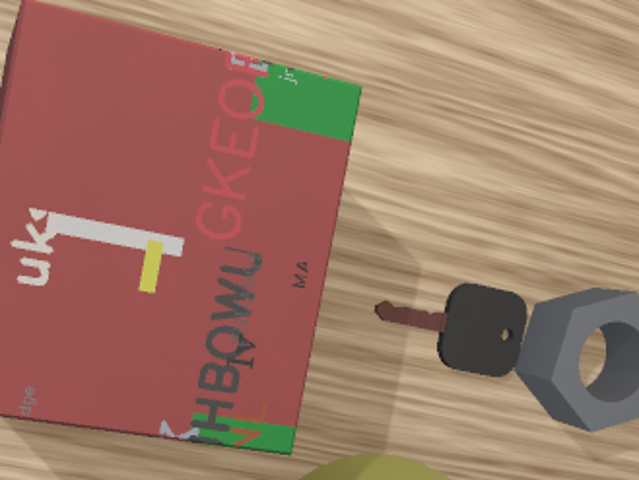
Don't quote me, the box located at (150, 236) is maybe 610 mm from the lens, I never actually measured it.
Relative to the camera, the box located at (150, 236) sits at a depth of 204 mm.
